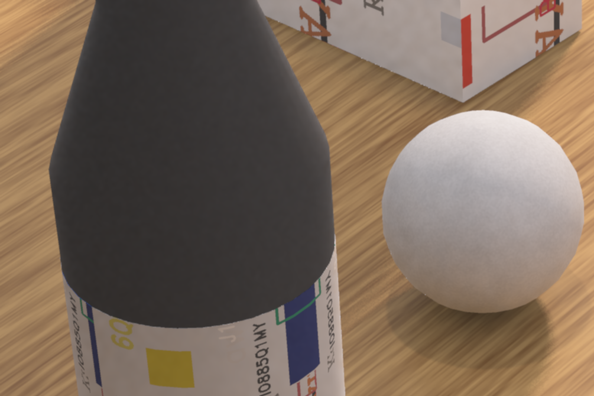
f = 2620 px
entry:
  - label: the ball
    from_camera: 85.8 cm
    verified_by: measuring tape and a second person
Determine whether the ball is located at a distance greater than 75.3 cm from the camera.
Yes
